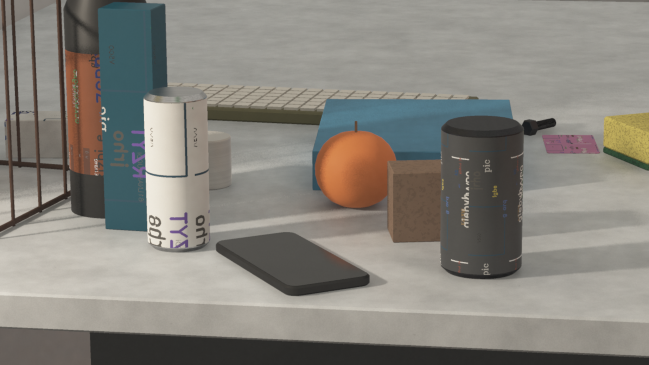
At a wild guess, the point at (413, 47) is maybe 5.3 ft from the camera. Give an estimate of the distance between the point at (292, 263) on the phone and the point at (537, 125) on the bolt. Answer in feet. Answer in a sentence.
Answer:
The 3D distance between the point at (292, 263) on the phone and the point at (537, 125) on the bolt comes to 1.9 ft.
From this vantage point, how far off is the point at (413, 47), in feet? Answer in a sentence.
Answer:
In camera coordinates, the point at (413, 47) has a depth of 8.6 ft.
